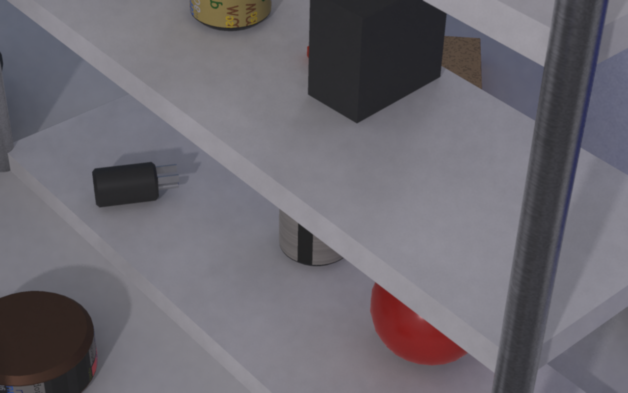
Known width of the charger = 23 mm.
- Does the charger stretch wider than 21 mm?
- yes
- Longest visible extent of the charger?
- about 49 mm
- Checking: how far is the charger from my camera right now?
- about 711 mm
